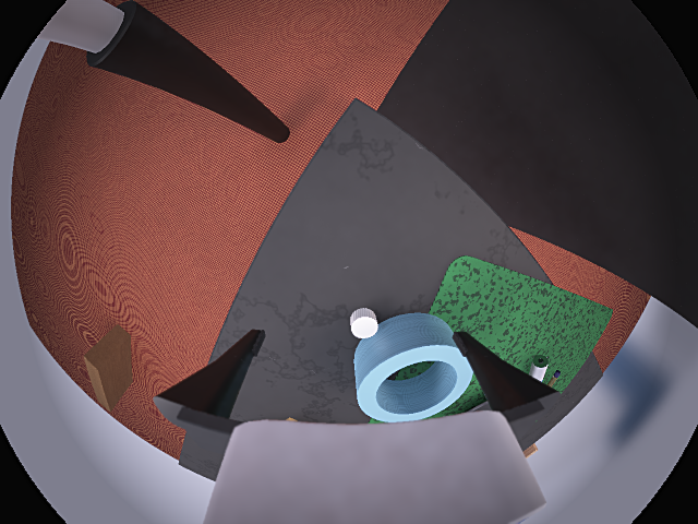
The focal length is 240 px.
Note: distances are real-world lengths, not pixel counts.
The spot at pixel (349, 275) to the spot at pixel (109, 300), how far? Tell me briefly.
roughly 2131 mm
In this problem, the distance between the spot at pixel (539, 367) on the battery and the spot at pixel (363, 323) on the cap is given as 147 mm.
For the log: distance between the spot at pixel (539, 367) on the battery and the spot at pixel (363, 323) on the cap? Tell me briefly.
Straight line: 147 mm.
